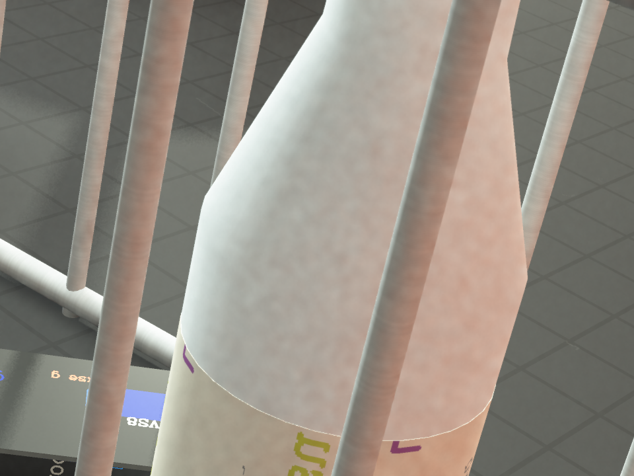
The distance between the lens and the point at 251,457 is 27.7 centimetres.
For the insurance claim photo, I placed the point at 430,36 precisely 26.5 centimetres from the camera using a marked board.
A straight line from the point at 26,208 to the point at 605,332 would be 22 centimetres long.
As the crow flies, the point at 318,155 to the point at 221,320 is 3.7 centimetres.
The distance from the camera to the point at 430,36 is 26.5 centimetres.
